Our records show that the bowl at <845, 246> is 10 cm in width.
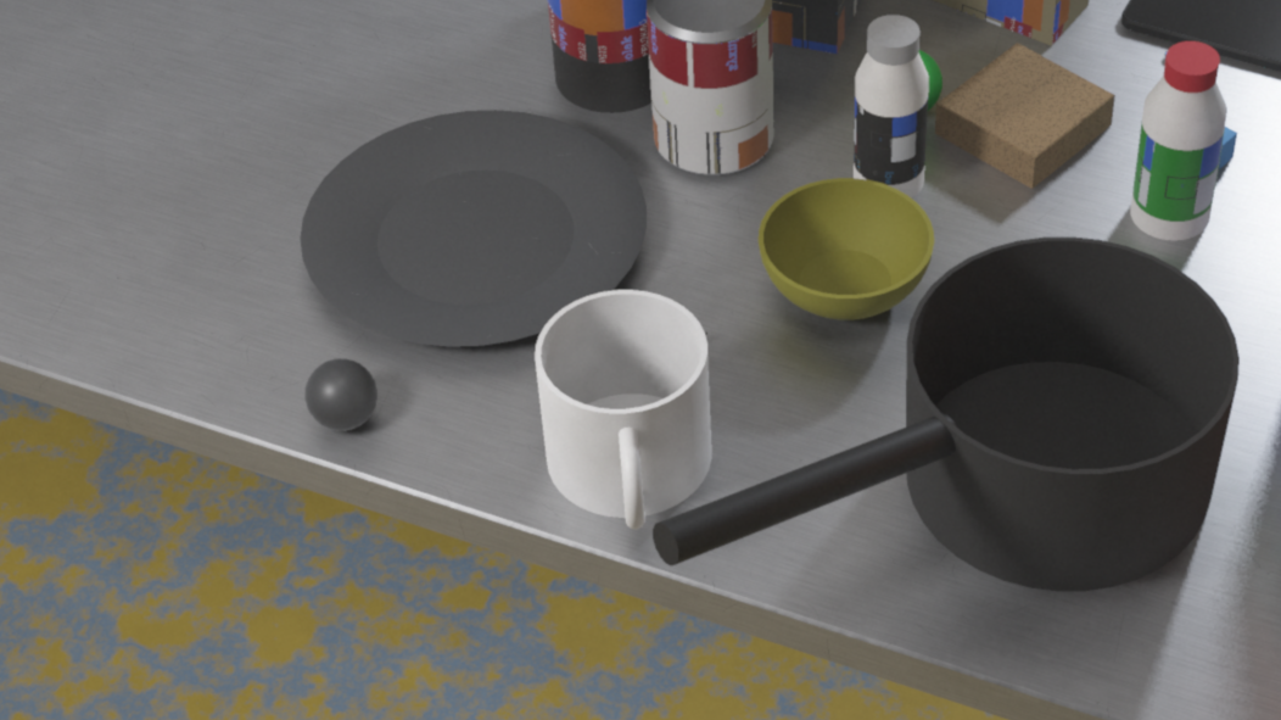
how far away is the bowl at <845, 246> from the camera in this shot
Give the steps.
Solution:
Physical span = 10.0 cm (as stated)
Edge pixels: (760, 249), (932, 249)
Span in pixels = 932 - 760 = 172 px
Focal length ≈ 2480 px
Depth = focal length * physical span / span in pixels = 2480 * 10.0 / 172 = 144.2 cm
